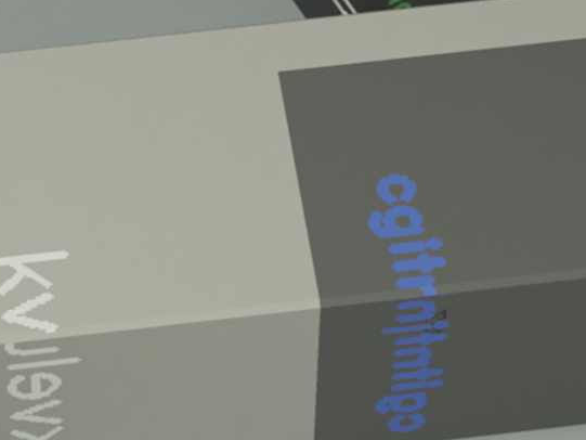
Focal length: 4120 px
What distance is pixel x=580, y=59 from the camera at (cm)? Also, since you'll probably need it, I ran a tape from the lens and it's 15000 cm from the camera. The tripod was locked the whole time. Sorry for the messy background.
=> About 52 cm, going by the photo. Is 15000 cm a typo?
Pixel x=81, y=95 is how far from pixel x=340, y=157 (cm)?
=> 3.4 cm
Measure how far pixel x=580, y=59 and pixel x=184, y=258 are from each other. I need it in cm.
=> 5.8 cm
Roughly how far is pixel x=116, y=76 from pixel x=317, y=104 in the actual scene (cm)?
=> 2.6 cm
